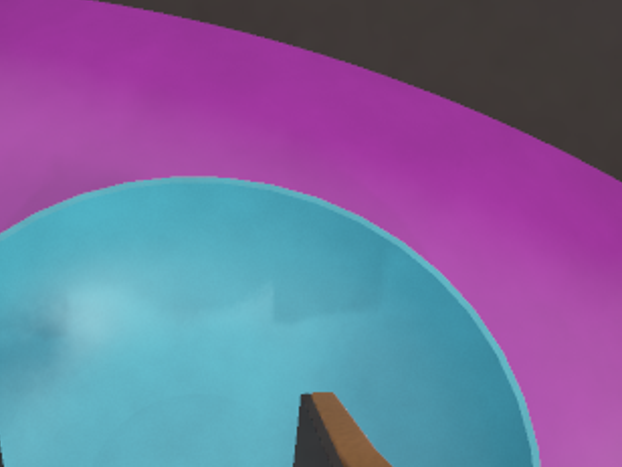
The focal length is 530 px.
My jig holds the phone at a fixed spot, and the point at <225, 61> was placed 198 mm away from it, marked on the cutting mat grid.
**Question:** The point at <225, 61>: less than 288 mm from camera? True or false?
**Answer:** true

